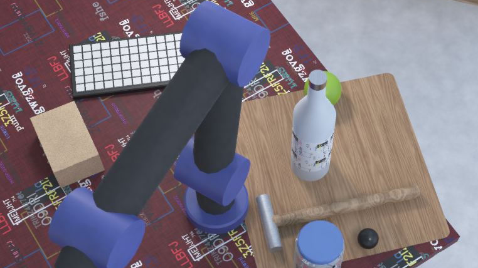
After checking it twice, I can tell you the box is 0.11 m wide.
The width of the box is 0.11 m.
